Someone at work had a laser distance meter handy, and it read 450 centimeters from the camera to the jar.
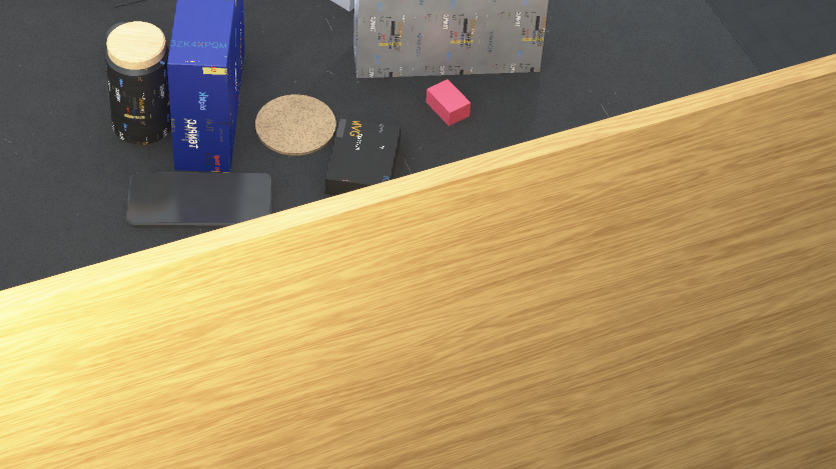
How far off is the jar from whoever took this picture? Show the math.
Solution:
Distance from the camera = 450.0 cm (given)
There's nothing to calculate: the depth is 450.0 cm.
